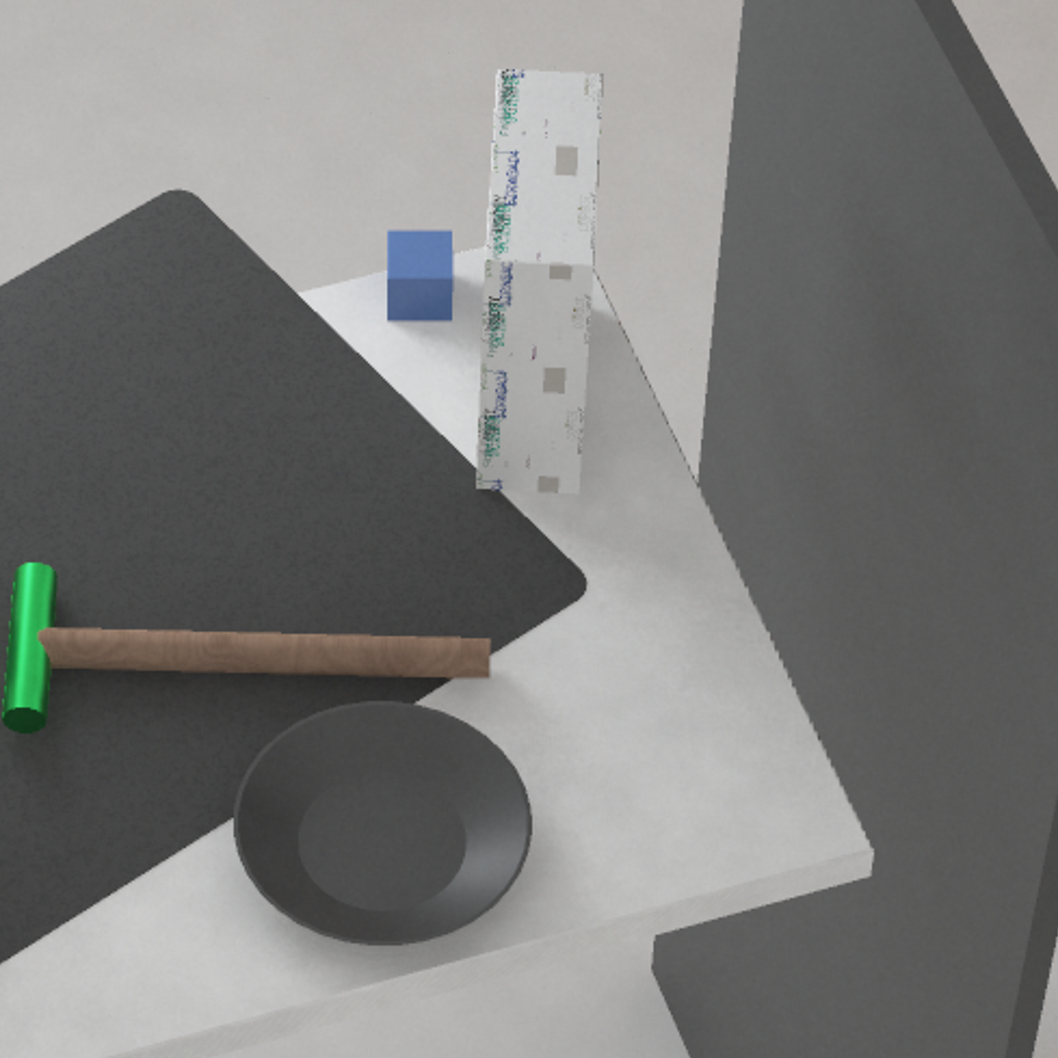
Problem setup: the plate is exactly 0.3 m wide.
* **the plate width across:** 0.3 m
